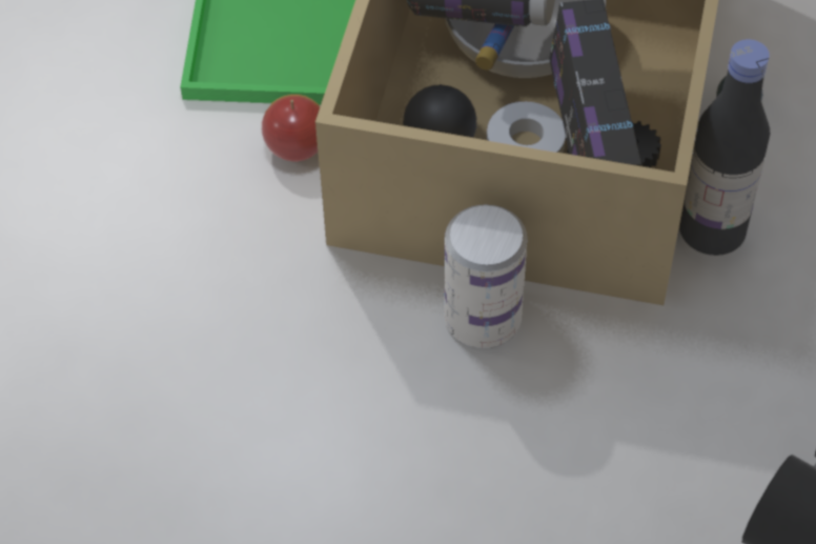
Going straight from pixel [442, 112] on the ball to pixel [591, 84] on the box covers 0.15 m.
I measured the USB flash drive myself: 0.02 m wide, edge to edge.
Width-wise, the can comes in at 0.06 m.
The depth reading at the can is 1.44 m.
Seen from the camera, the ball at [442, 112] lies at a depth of 1.59 m.
